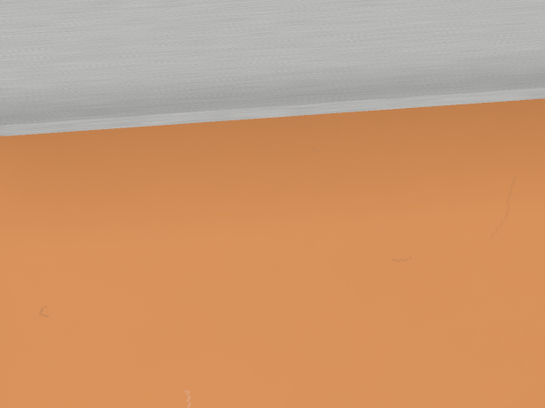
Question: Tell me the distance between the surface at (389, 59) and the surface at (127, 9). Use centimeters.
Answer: Somewhere around 9.1 centimetres.

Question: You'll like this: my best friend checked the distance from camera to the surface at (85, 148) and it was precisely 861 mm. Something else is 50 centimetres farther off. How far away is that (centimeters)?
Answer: It works out to 136.1 centimetres.

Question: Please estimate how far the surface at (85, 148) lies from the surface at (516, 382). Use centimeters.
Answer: It comes to 14.4 centimetres.

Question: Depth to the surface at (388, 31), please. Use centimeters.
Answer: The depth is 81.2 centimetres.

